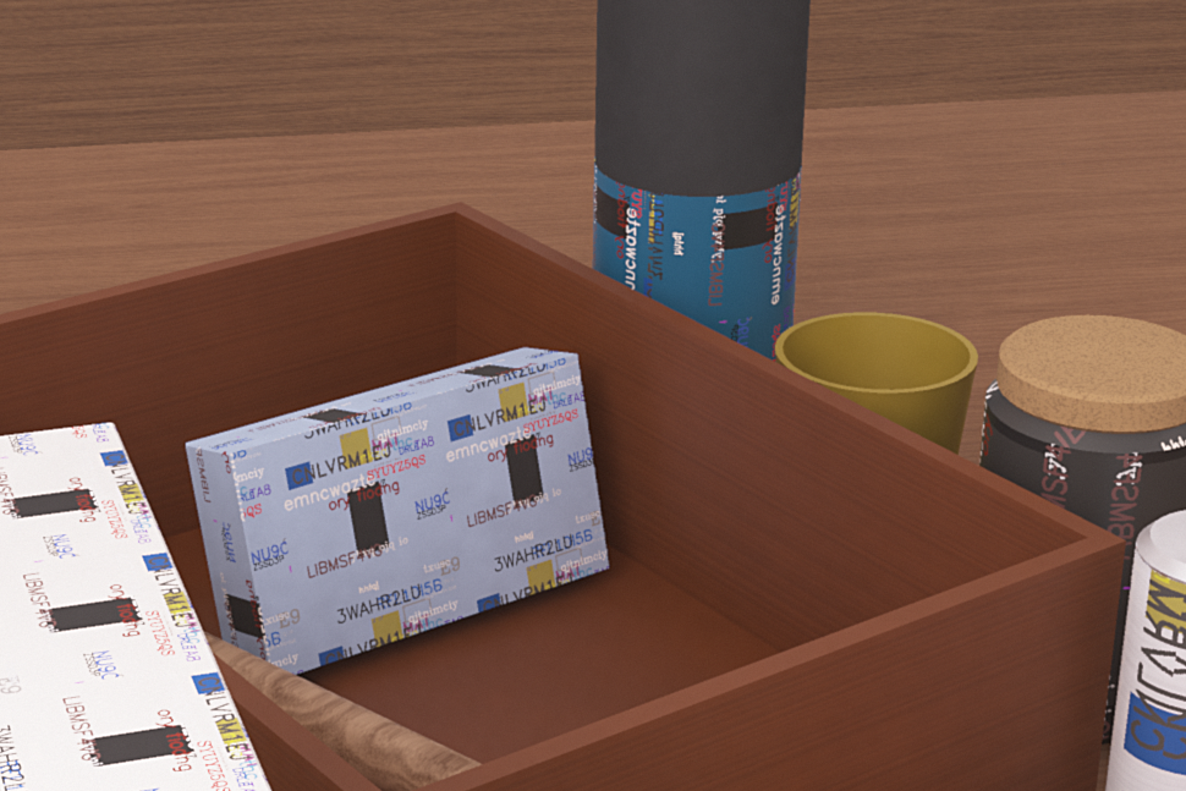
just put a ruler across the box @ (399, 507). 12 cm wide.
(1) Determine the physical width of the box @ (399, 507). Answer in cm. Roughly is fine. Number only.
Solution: 12
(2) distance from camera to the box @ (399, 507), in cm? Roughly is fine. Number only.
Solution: 132
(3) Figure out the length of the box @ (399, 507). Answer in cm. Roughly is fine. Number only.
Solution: 21
